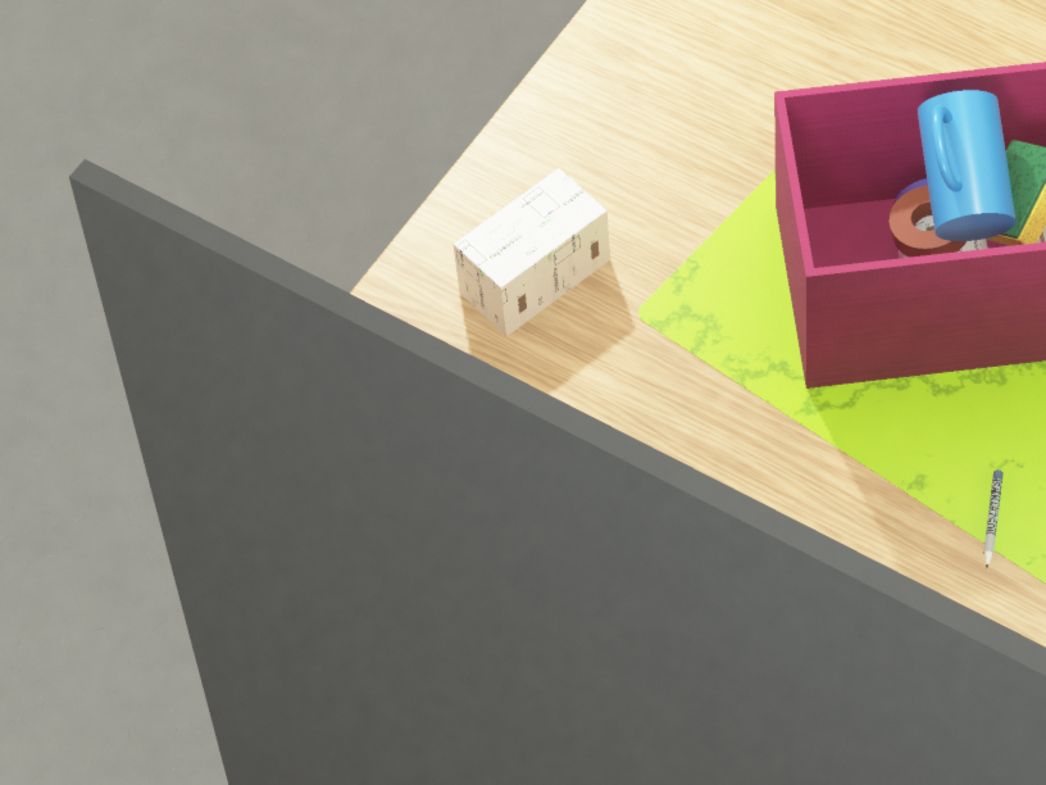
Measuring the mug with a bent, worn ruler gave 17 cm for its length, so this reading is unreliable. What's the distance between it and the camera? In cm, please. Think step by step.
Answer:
Actual size ≈ 12.8 cm
Edge pixels: (955, 91), (977, 238)
Apparent size = √((977 - 955)² + (238 - 91)²) = 149 px
Focal length ≈ 3770 px
Depth = focal length · actual size / apparent size = 3770 · 12.8 / 149 = 323.9 cm
